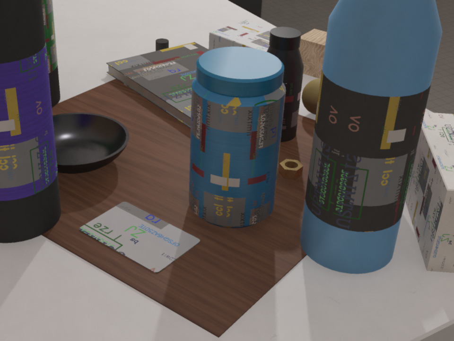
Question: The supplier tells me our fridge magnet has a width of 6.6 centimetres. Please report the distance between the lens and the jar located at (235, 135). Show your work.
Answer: Actual size ≈ 7.1 cm
Edges: (190, 136), (280, 138)
Size in pixels = √((280 − 190)² + (138 − 136)²) = 90 px
Focal length ≈ 690 px
Depth = focal length × actual size ÷ size in pixels = 690 × 7.1 ÷ 90 = 54.4 cm
